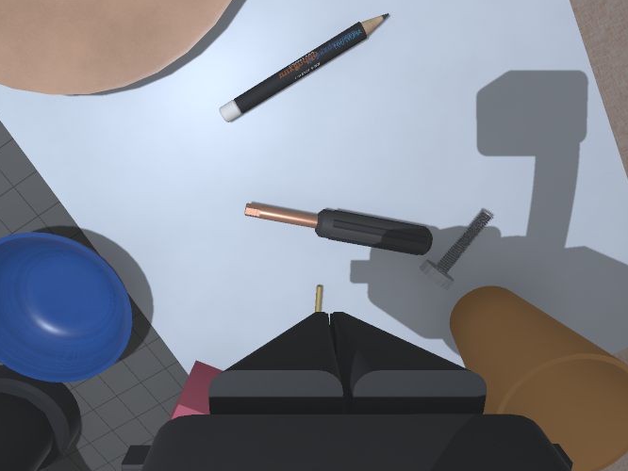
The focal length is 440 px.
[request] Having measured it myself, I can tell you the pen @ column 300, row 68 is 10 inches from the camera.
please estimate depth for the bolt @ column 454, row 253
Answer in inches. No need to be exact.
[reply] roughly 11 inches
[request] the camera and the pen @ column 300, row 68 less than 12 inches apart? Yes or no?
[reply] yes
